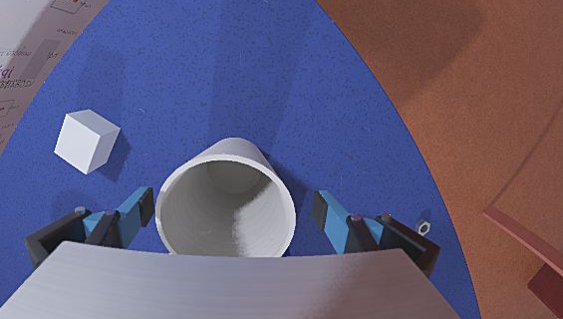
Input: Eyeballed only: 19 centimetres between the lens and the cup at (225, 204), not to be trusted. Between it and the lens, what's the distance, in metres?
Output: 0.236 m
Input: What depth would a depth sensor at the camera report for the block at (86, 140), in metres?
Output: 0.192 m
